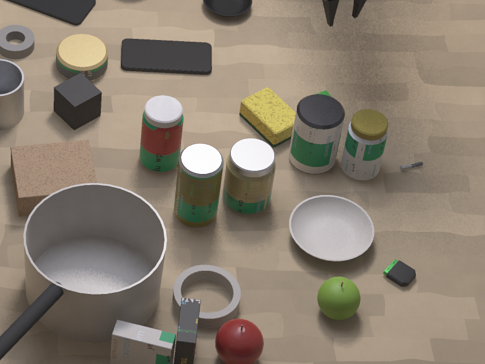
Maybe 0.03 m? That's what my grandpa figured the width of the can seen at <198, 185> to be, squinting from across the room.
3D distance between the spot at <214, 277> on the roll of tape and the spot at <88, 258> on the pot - 0.19 m
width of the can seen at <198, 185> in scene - 0.07 m
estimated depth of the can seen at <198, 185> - 2.34 m
